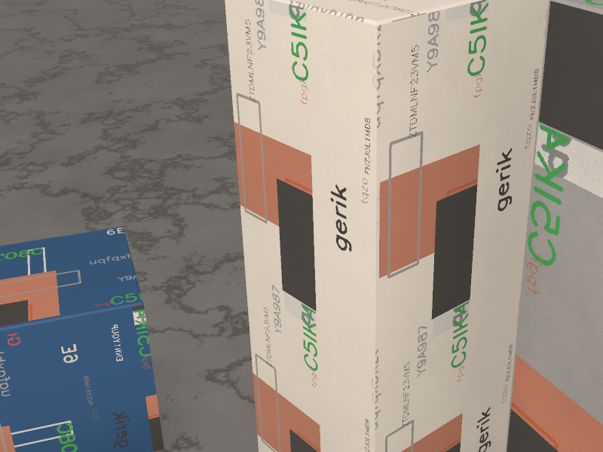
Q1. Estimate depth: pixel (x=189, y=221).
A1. Roughly 57.9 centimeters

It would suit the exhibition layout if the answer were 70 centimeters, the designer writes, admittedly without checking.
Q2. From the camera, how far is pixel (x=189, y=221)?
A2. Roughly 57.9 centimeters

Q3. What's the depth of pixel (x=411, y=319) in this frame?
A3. Roughly 26.4 centimeters

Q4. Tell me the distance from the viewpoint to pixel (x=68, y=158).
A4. Roughly 69 centimeters

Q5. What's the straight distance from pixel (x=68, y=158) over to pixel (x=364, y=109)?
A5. Roughly 50.8 centimeters

